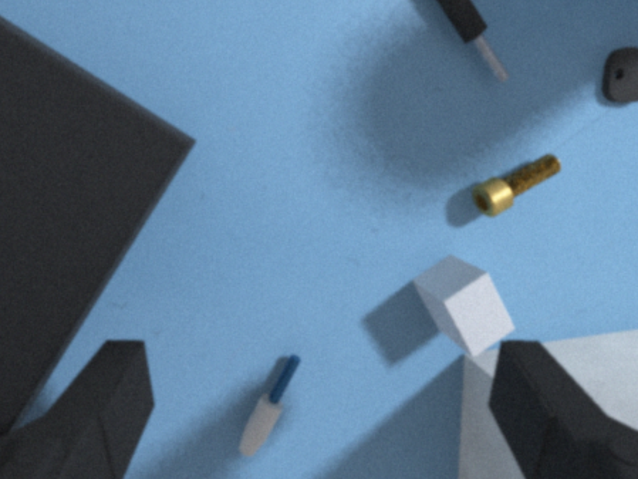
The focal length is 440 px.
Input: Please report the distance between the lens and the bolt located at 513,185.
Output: 151 millimetres.
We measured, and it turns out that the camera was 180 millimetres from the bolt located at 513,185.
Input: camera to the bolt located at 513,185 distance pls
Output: 180 millimetres.
